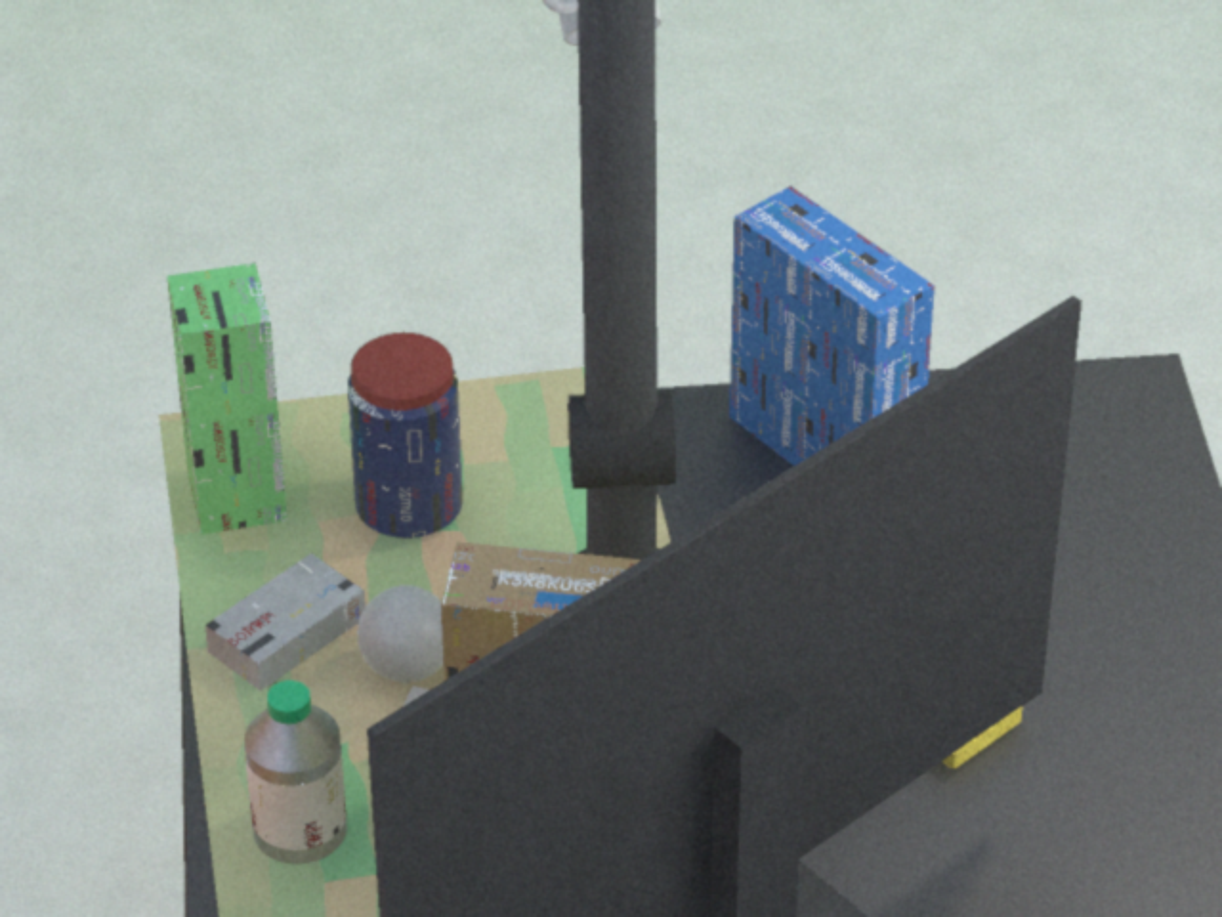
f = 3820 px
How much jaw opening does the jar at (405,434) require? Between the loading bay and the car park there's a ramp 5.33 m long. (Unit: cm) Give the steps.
Depth ≈ 288.2 cm
Edge pixels: (351, 437), (458, 433)
Size in pixels = sqrt((458 - 351)^2 + (437 - 433)^2) = 107 px
True size = depth * size in pixels / focal length = 288.2 * 107 / 3820 = 8.1 cm
